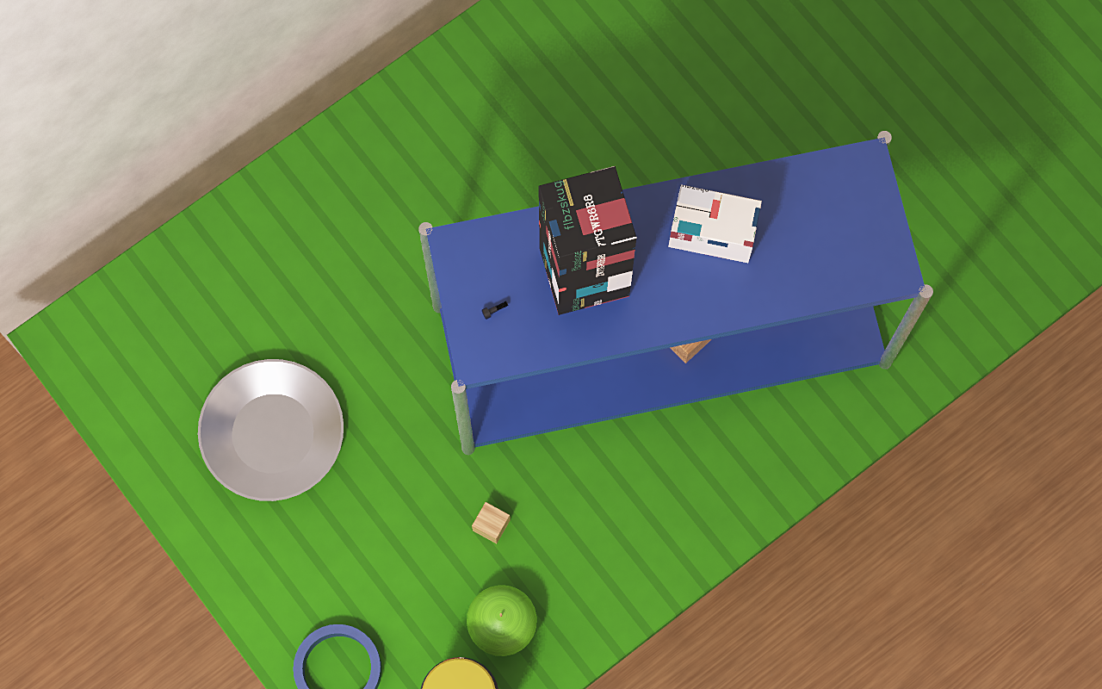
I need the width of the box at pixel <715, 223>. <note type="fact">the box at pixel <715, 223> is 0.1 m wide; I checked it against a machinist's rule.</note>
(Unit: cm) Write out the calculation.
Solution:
Actual size ≈ 10.0 cm (from the question)
So the width is 10.0 cm.
